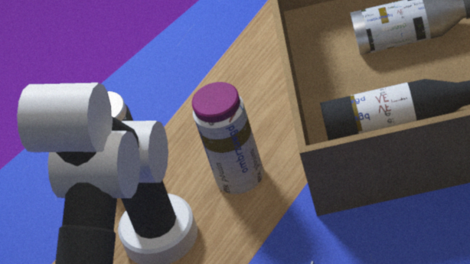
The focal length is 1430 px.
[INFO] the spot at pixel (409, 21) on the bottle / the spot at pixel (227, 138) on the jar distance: 1.1 feet.
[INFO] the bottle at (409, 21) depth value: 6.3 feet.
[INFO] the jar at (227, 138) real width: 0.2 feet.
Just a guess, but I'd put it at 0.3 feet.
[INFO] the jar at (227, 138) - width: 0.2 feet.
